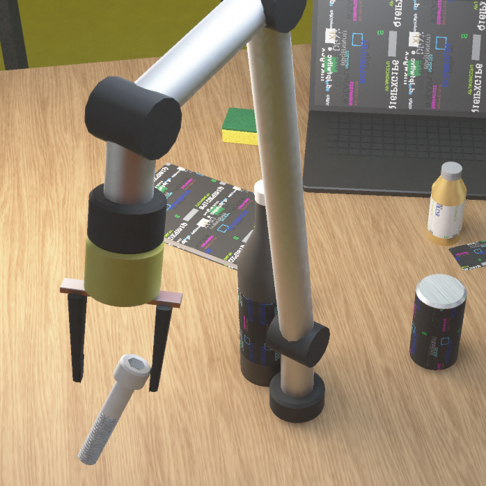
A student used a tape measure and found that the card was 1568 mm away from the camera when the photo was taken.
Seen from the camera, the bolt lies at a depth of 960 mm.
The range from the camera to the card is 1568 mm.
